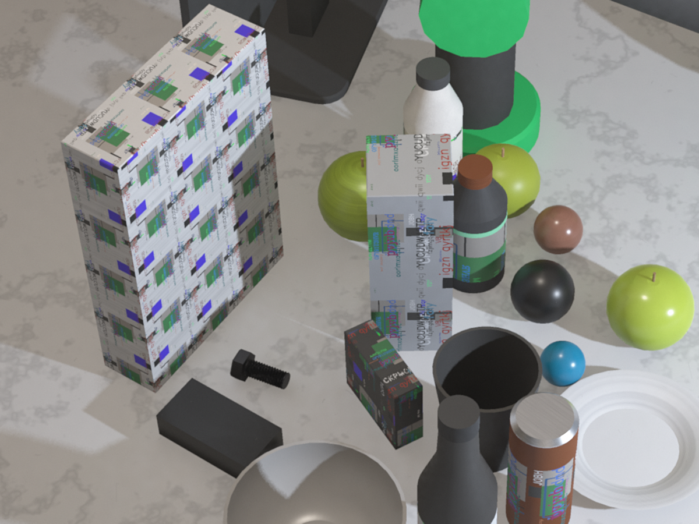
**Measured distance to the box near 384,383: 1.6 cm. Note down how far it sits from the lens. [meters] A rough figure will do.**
1.6 cm can't be right. It looks like about 1.6 m.

